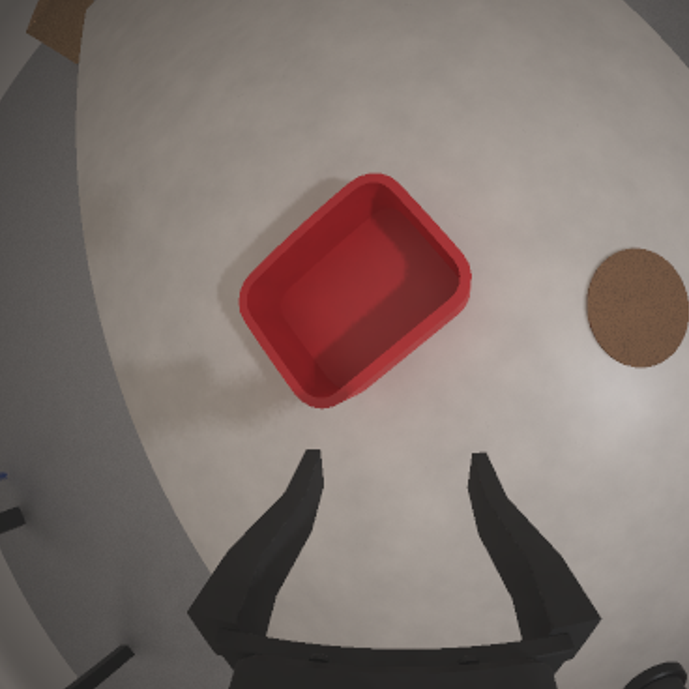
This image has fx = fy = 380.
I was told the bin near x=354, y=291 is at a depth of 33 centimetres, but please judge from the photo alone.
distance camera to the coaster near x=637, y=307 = 24 centimetres
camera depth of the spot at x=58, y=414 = 162 centimetres
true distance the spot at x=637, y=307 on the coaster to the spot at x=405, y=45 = 35 centimetres
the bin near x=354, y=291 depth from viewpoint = 32 centimetres
